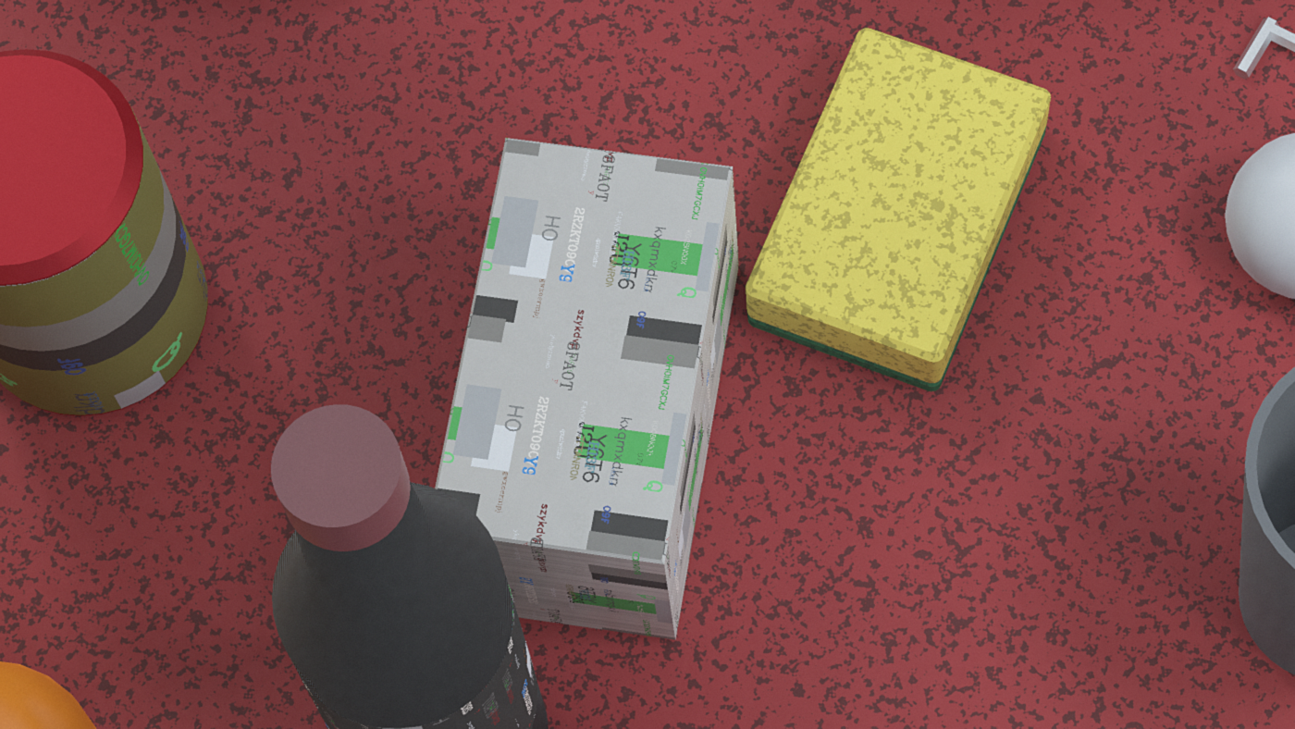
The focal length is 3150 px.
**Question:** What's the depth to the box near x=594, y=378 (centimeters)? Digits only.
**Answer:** 89.6

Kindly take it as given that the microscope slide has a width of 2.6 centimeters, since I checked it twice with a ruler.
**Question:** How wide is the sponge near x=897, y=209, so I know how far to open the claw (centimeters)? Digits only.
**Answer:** 6.6

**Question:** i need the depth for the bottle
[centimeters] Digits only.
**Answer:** 76

